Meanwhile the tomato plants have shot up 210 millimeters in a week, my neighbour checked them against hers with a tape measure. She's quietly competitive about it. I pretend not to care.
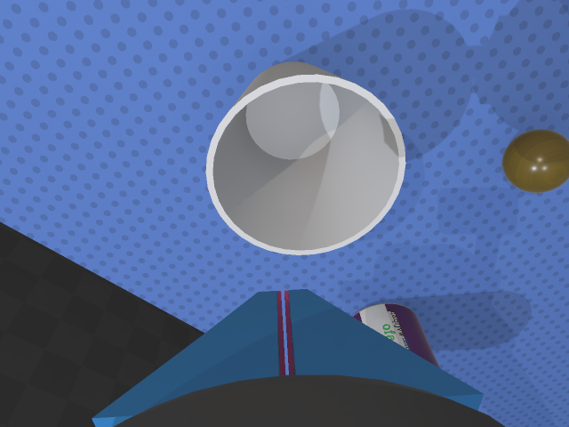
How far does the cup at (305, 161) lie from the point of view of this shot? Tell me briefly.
The range from the camera to the cup at (305, 161) is 271 millimeters.
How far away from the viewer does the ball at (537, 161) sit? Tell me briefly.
The ball at (537, 161) sits 251 millimeters from the camera.
